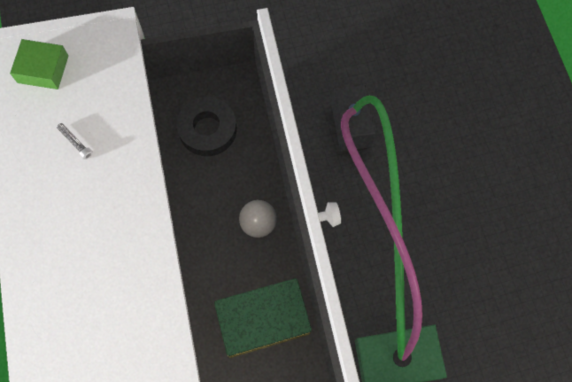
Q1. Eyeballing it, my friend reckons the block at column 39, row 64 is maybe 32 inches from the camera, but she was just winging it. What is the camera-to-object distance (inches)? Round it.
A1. about 28 inches

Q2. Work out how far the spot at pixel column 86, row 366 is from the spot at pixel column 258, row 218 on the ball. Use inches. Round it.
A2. about 9 inches

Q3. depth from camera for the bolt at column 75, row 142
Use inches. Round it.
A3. about 27 inches

